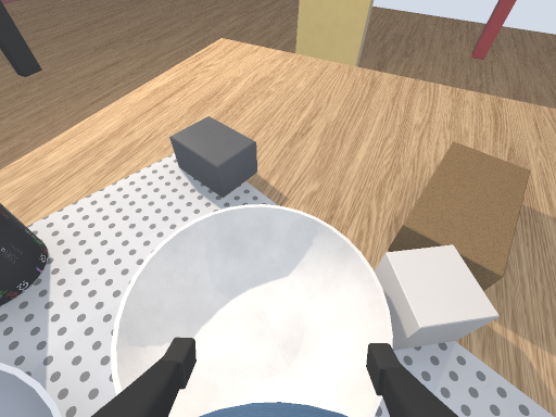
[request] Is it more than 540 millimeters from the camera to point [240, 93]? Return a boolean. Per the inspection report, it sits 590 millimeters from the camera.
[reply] True
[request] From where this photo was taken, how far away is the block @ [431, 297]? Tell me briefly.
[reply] 235 millimeters from the camera.
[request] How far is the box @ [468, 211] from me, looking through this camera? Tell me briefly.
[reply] Depth: 322 millimeters.
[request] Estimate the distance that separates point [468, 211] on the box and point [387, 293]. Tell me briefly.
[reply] Straight line: 149 millimeters.
